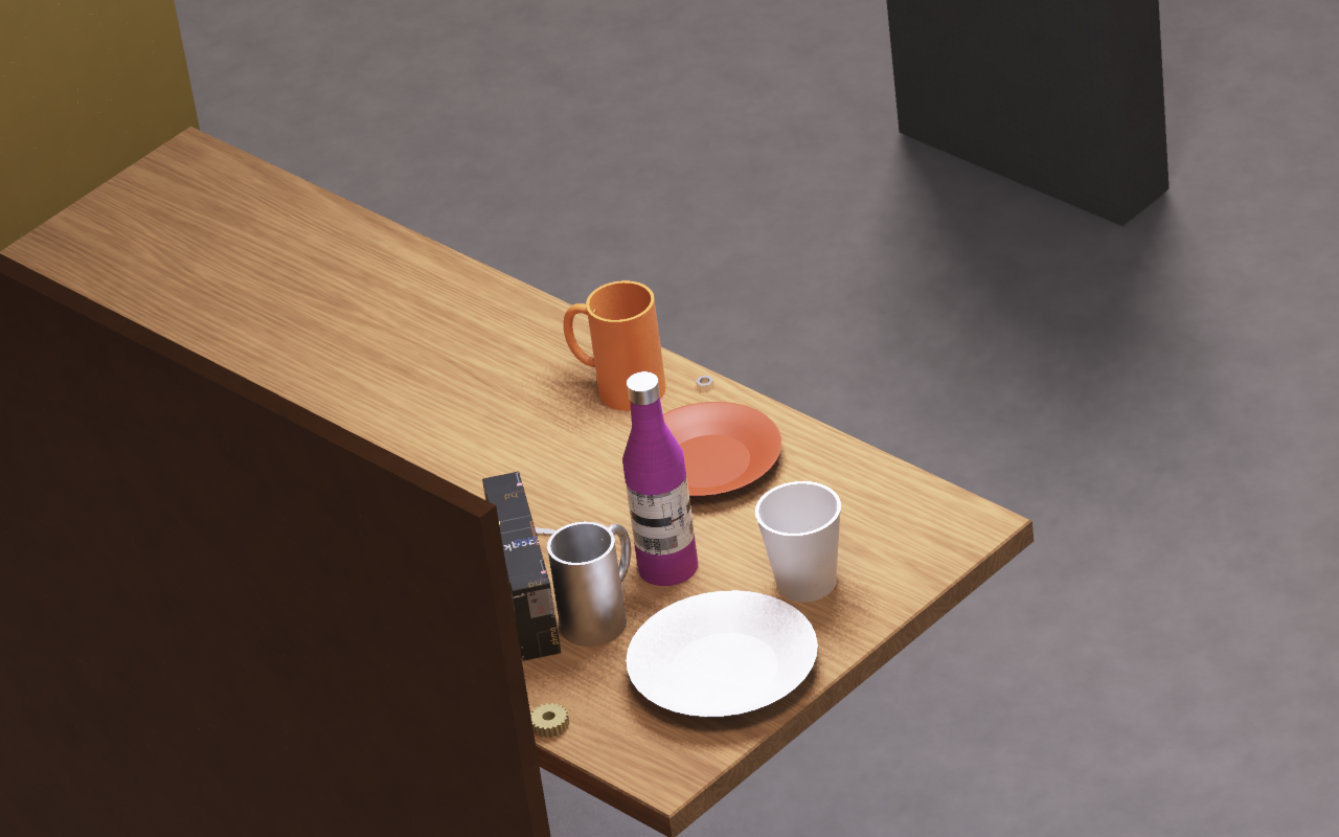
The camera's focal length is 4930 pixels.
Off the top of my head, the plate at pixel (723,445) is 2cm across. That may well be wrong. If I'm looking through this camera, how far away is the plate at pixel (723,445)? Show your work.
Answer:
True span: about 9.7 cm
Opposite edges: (684, 456), (774, 424)
Span in the image = sqrt((774 - 684)^2 + (456 - 424)^2) = 96 px
Distance = focal length * true span / span in the image = 4930 * 9.7 / 96 = 498.1 cm
